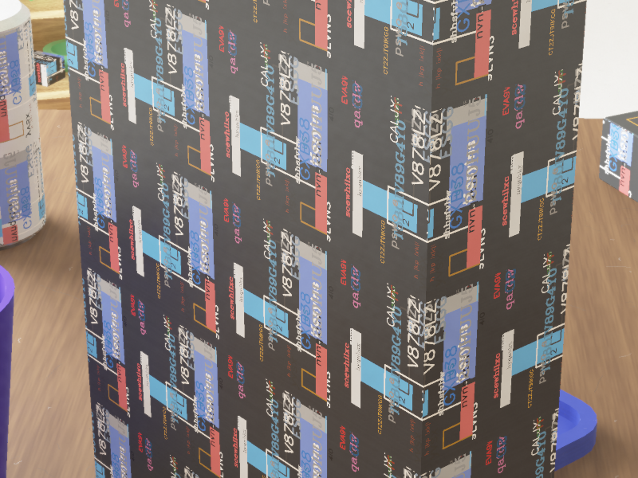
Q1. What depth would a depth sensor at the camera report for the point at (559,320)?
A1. approximately 52.1cm

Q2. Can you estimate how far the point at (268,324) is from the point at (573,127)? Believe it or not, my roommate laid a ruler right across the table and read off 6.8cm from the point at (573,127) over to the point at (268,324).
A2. 6.8cm

